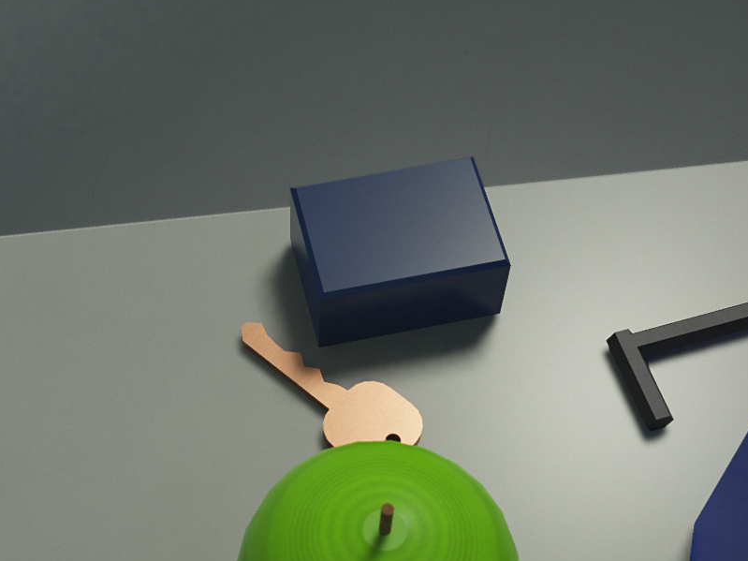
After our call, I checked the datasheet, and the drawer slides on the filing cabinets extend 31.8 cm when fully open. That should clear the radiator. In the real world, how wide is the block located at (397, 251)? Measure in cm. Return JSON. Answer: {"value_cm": 5.1}
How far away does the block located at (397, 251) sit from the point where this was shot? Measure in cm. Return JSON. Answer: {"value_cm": 36.3}
